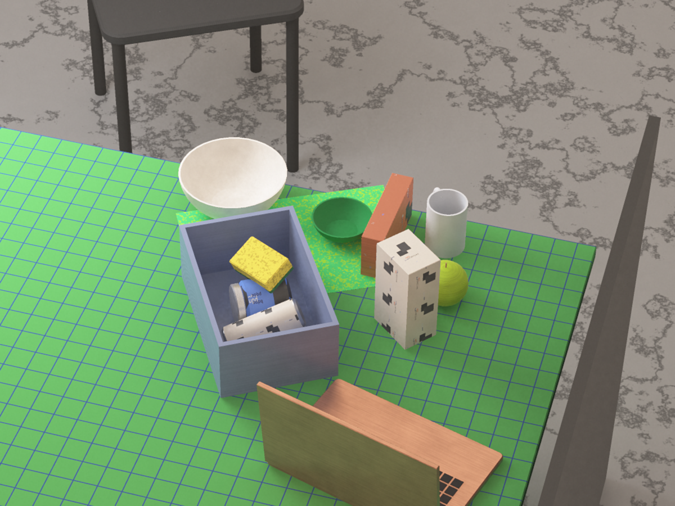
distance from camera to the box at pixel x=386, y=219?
3.62 m.

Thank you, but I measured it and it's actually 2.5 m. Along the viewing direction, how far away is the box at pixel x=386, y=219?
2.5 m.

